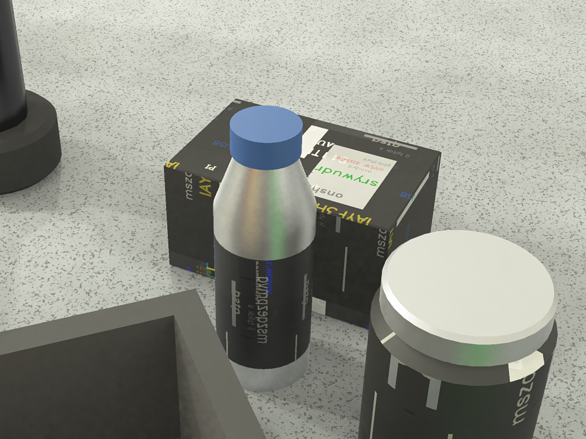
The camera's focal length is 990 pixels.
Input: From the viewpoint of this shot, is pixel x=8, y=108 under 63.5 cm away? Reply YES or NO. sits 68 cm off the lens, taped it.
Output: NO
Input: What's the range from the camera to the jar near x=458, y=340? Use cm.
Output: ~42 cm
